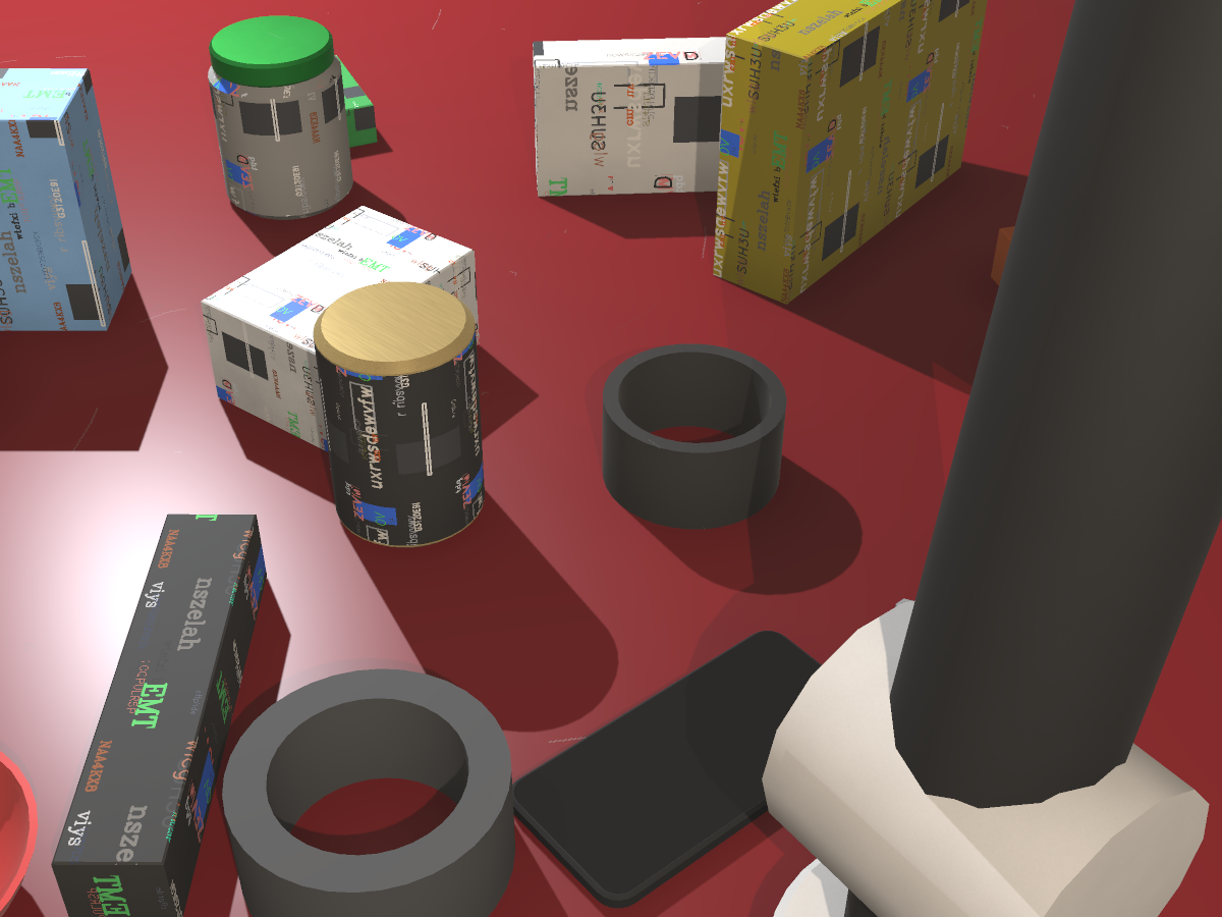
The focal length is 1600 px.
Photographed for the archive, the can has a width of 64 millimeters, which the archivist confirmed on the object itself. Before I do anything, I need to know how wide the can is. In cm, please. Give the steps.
Actual size: about 6.4 cm (as stated)
There's nothing to calculate: the width is 6.4 cm.
